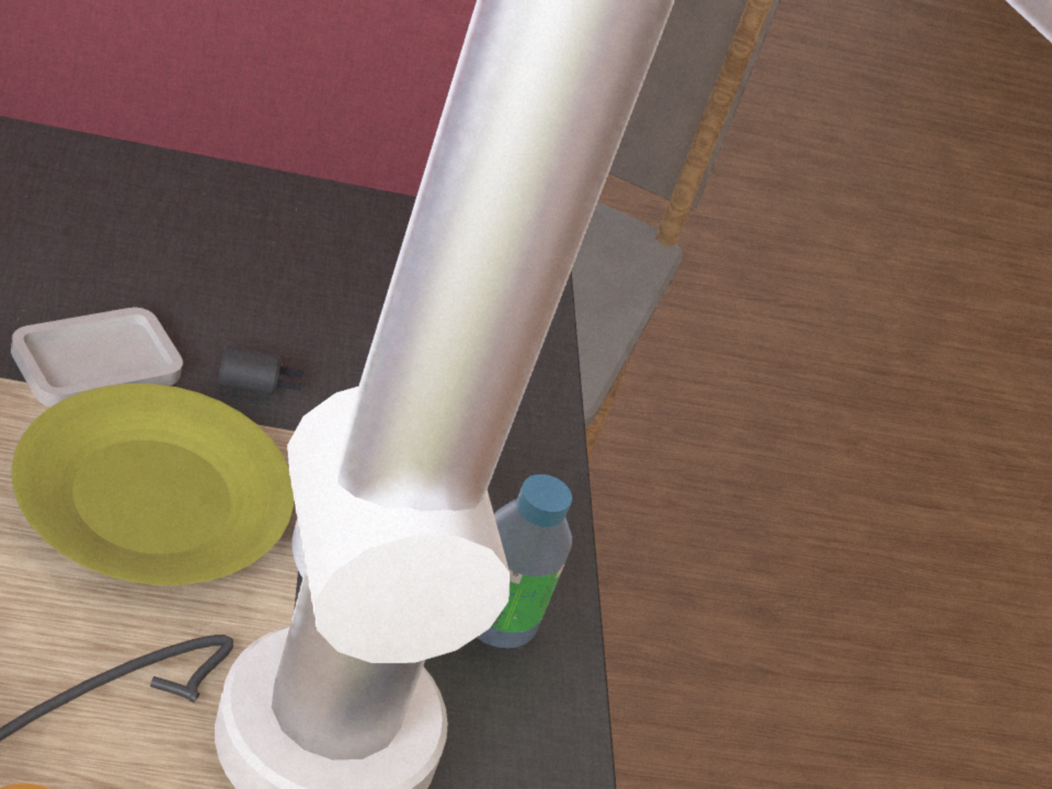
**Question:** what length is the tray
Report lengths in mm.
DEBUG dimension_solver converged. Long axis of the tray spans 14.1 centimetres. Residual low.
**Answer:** 141

